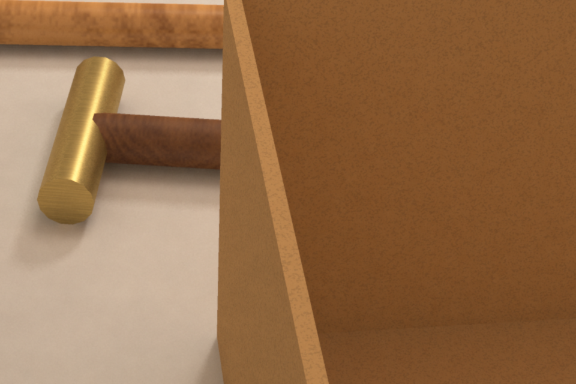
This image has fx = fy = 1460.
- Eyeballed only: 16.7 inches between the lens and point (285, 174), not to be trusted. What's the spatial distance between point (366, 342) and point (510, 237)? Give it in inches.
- 3 inches
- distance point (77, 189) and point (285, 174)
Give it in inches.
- 5.5 inches
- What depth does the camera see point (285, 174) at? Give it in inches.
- 22.8 inches
